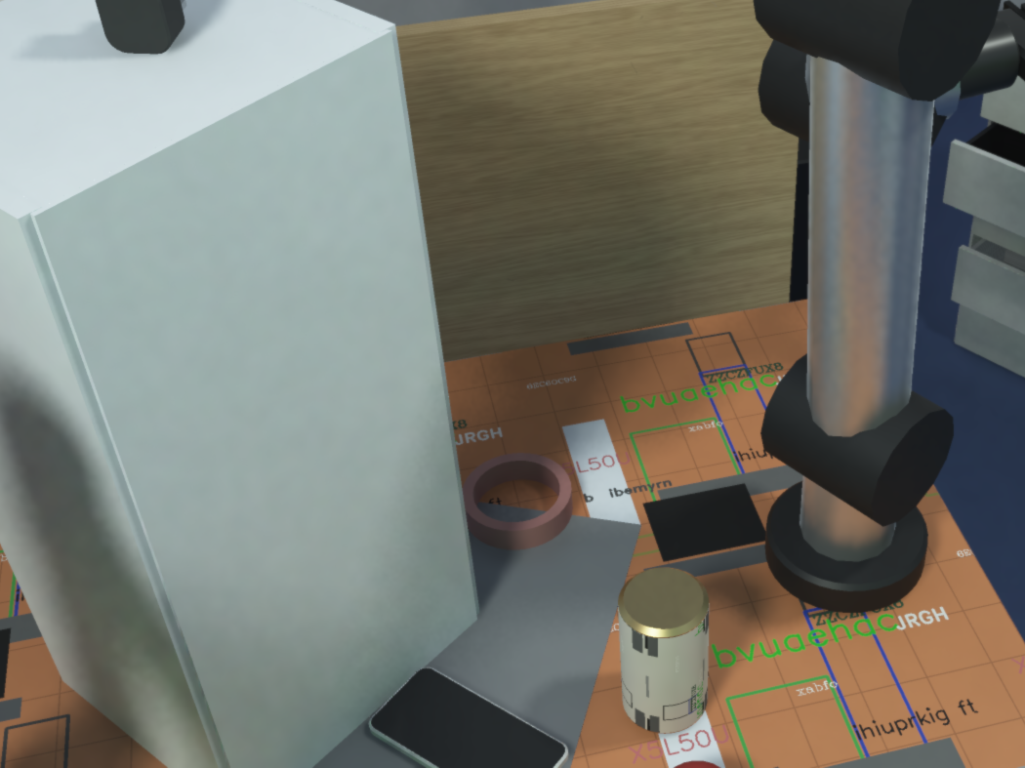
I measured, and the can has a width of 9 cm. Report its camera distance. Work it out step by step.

True size = 9.0 cm (from the question)
Endpoints: (620, 650), (708, 650)
Size in the image = 708 - 620 = 88 px
Focal length ≈ 1440 px
Distance from the camera = focal length * true size / size in the image = 1440 * 9.0 / 88 = 147.3 cm
